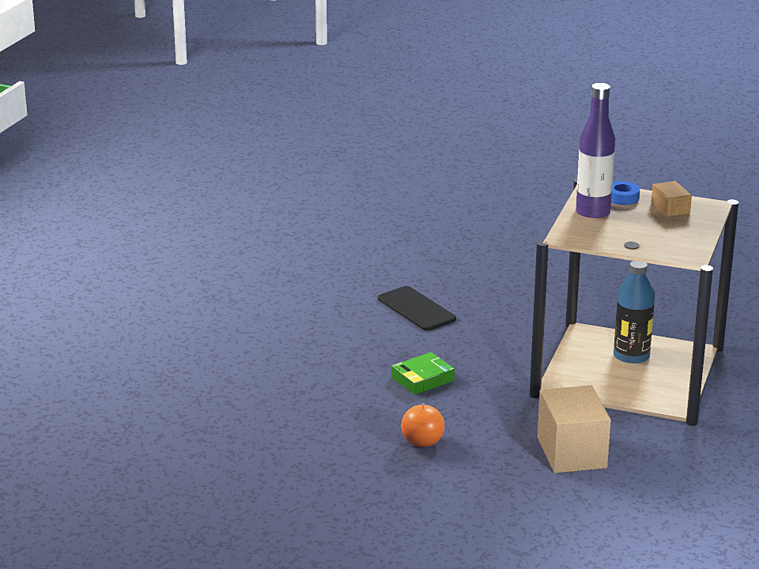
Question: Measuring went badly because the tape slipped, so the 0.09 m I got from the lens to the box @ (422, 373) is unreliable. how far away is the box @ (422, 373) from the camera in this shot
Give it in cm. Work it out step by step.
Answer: Real size ≈ 9.5 cm
Edge pixels: (398, 381), (448, 364)
Apparent size = √((448 - 398)² + (381 - 364)²) = 53 px
Focal length ≈ 1820 px
Depth = focal length × real size / apparent size = 1820 × 9.5 / 53 = 326.2 cm
